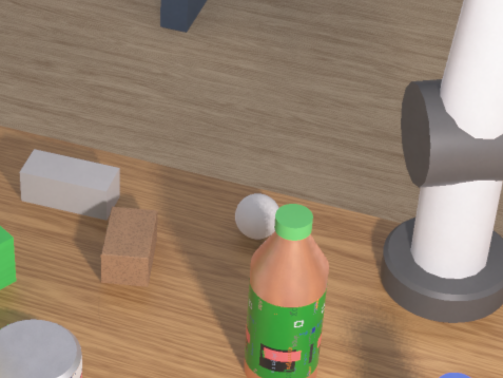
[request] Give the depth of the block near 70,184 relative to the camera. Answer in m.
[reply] 1.52
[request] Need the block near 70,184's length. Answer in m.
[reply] 0.1
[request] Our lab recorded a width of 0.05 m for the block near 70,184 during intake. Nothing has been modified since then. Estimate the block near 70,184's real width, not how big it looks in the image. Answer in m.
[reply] 0.05
